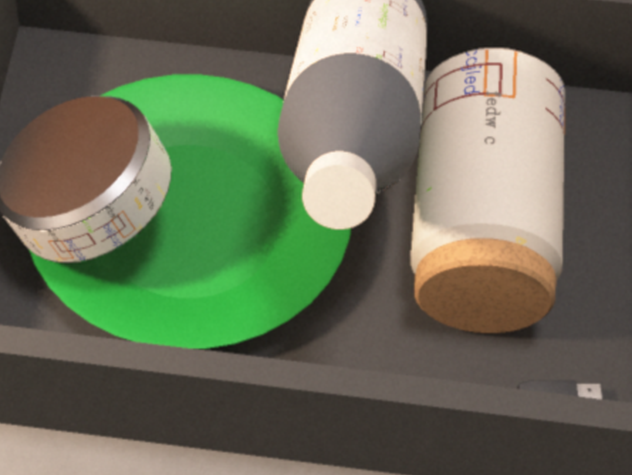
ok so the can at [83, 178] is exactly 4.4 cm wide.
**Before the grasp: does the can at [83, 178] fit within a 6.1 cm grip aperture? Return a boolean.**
true

